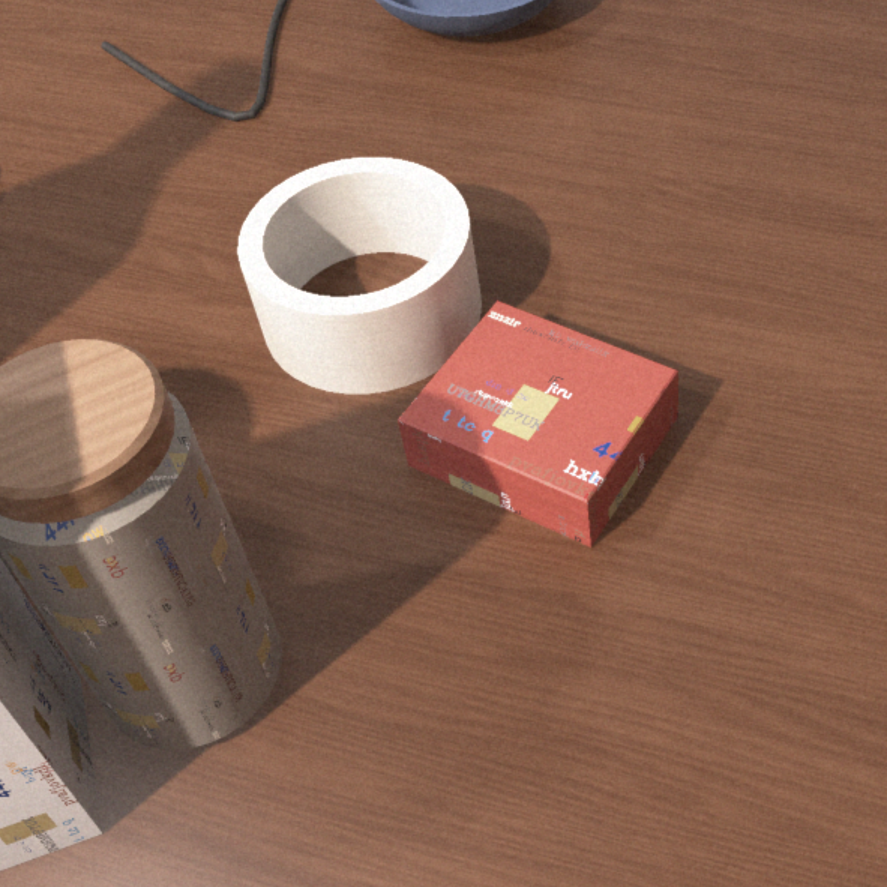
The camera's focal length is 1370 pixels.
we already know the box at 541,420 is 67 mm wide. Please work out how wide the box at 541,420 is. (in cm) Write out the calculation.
True span ≈ 6.7 cm (given)
No estimate is needed, so the answer is 6.7 cm.
